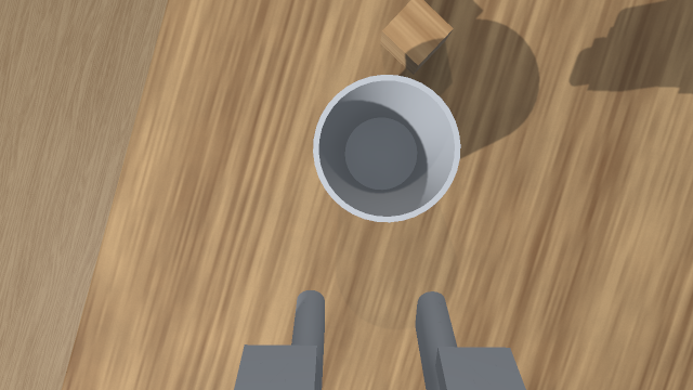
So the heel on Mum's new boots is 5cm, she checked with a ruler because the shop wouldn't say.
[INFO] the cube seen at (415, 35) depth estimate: 31cm
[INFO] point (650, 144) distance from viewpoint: 34cm
